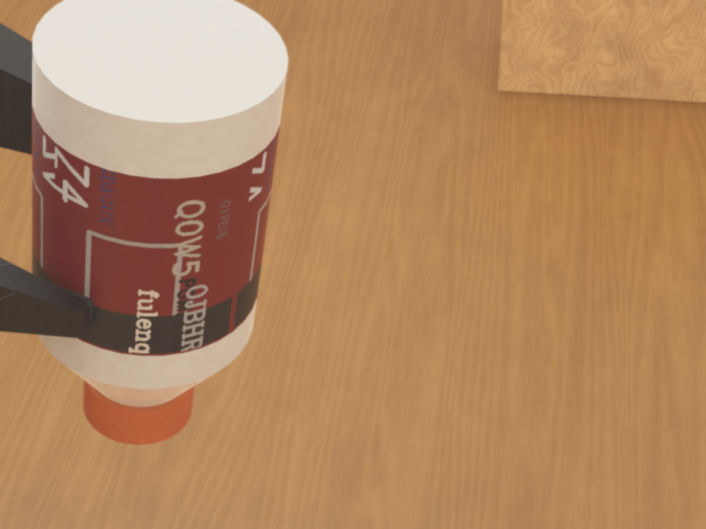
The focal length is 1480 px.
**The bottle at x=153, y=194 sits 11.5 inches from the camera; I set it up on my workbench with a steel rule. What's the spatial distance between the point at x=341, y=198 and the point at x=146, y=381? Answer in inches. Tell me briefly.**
The distance from the point at x=341, y=198 to the point at x=146, y=381 is 48 inches.

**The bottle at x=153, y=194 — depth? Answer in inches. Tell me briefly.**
The bottle at x=153, y=194 sits 11.5 inches from the camera.

